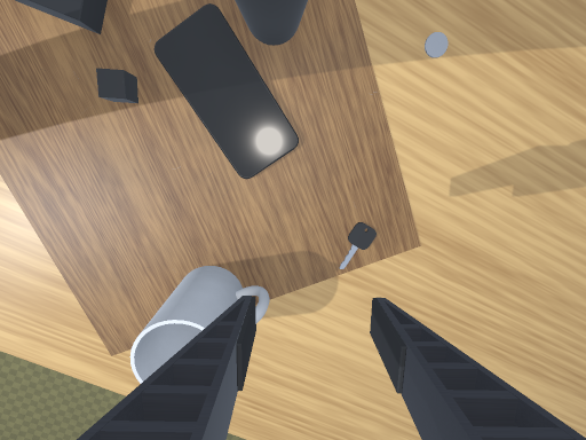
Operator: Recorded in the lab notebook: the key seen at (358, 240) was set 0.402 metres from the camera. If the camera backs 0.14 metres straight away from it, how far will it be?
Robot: 0.542 metres
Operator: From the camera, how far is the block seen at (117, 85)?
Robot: 0.32 metres
